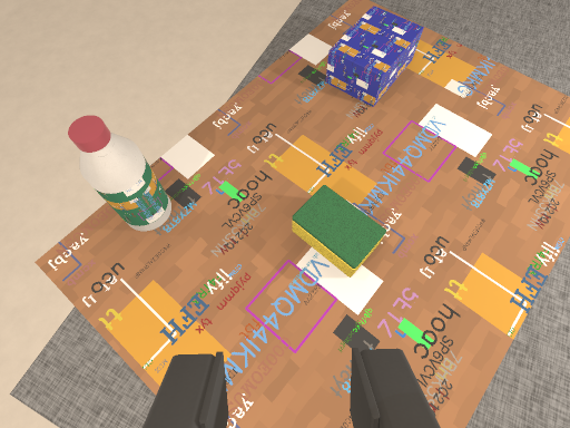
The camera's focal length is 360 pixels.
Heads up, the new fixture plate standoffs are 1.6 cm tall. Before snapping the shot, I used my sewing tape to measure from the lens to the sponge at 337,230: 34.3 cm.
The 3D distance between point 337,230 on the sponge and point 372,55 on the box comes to 22.1 cm.
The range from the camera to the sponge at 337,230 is 34.3 cm.
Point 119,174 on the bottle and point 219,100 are 130.8 cm apart.
